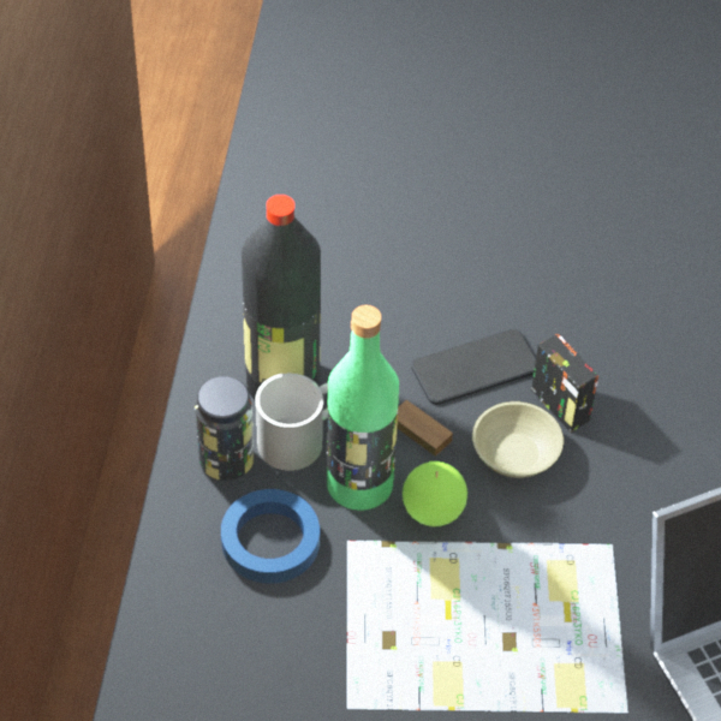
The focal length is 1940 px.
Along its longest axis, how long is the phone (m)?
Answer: It comes to about 0.14 m.
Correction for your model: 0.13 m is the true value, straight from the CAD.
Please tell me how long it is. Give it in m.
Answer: 0.13 m.
